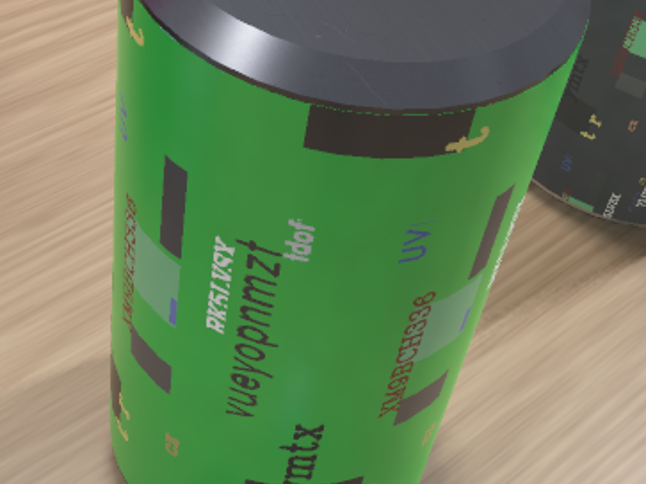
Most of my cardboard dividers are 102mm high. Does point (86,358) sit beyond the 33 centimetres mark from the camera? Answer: No
